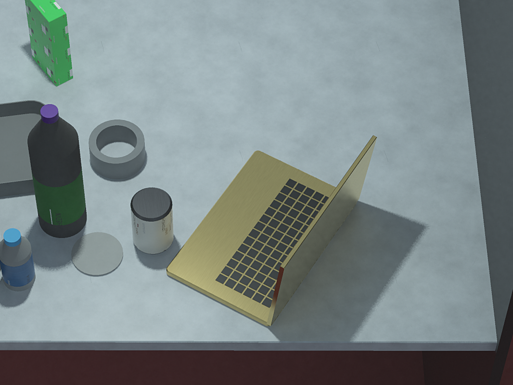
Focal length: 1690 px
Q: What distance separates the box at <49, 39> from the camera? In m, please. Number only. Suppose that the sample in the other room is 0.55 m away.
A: 3.17
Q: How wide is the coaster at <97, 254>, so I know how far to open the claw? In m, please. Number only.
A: 0.09
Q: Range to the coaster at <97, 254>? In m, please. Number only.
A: 3.03
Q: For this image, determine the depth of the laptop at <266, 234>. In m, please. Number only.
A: 3.05
